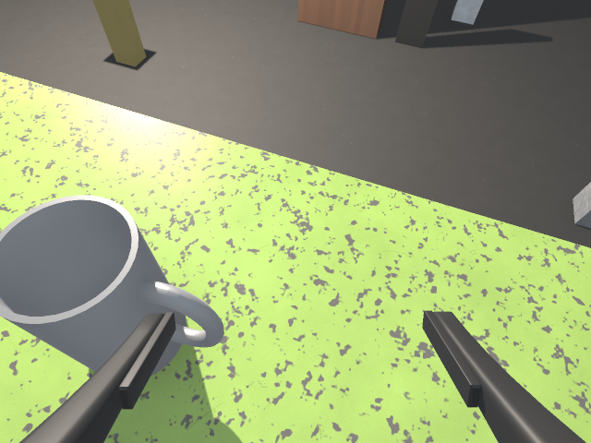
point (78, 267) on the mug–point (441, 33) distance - 2.357 metres
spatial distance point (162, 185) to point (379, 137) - 1.371 metres
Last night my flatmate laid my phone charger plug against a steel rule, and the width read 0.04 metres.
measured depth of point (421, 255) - 0.296 metres
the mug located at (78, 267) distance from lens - 0.218 metres
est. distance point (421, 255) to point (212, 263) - 0.165 metres
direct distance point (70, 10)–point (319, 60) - 1.431 metres
